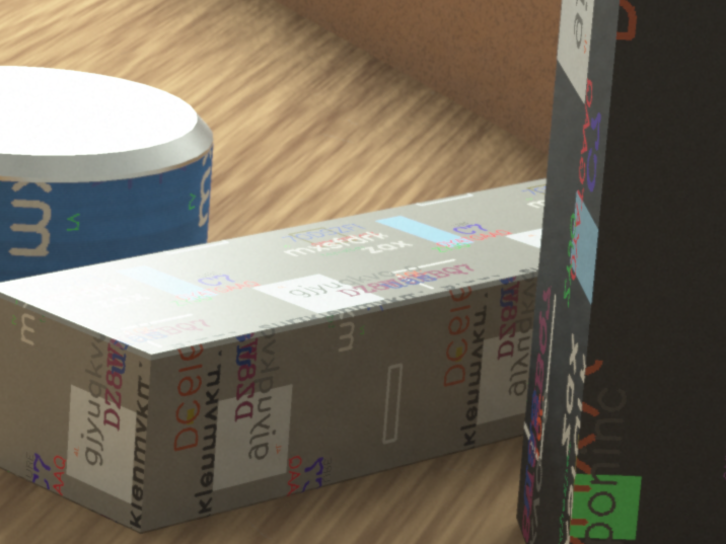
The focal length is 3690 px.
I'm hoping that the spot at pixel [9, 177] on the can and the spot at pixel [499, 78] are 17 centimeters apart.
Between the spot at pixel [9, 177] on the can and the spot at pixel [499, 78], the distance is 22.6 centimeters.
